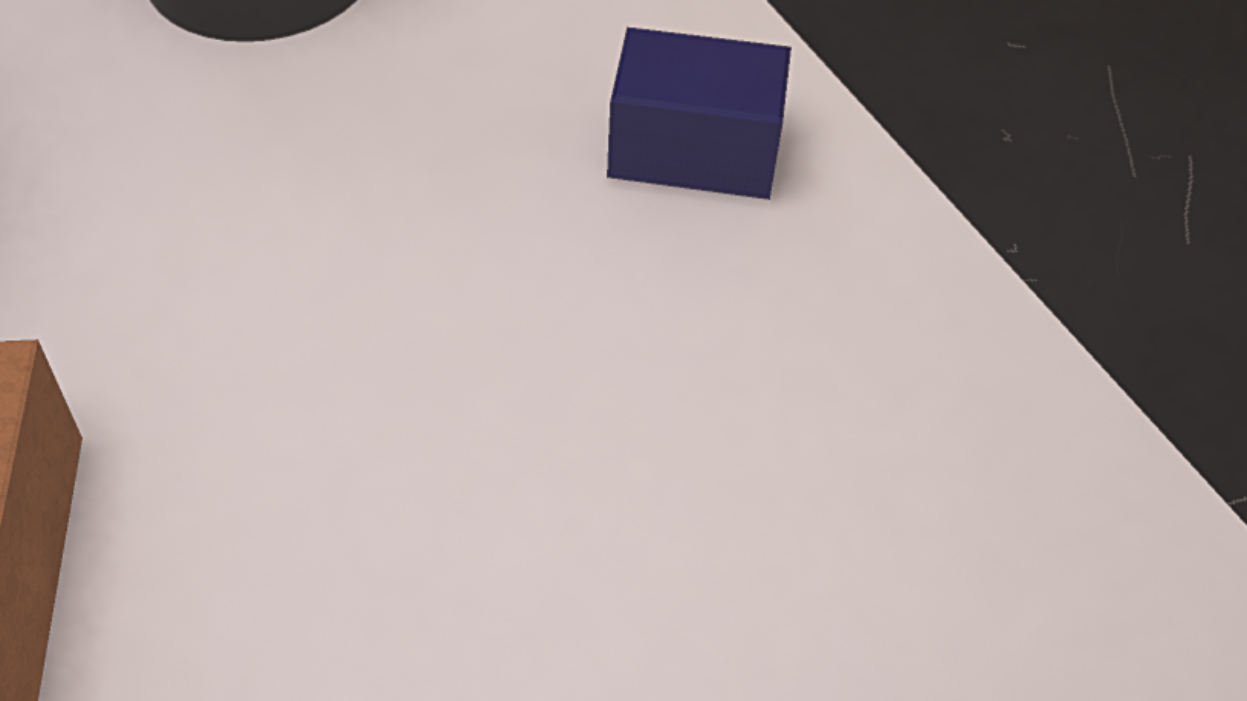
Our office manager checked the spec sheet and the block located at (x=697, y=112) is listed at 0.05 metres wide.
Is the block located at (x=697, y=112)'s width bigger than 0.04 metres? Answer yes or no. Yes
